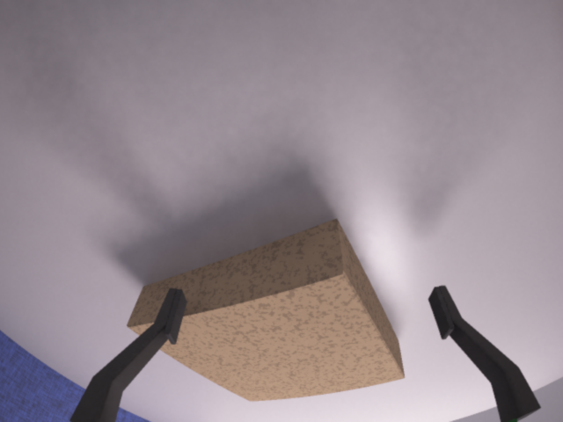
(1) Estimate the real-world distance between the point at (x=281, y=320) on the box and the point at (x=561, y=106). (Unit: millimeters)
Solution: The distance is about 154 mm.
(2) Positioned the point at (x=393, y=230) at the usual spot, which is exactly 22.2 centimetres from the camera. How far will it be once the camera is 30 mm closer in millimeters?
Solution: Going by the figure you gave, it's 192 mm.
